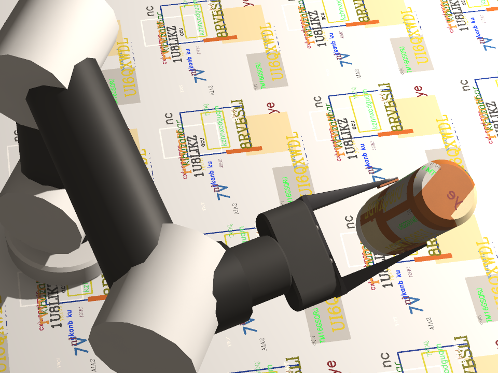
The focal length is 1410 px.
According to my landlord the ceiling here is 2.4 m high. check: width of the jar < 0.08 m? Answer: yep
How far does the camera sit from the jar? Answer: about 1.31 m
